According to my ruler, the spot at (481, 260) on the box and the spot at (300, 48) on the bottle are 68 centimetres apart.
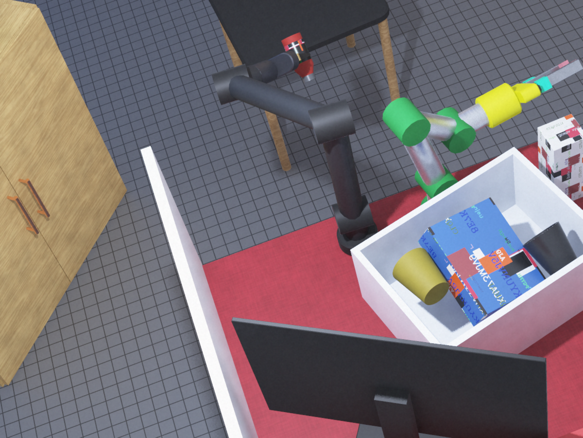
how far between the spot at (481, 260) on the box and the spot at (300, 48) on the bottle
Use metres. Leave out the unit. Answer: 0.68
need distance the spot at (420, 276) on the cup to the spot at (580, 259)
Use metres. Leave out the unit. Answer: 0.3
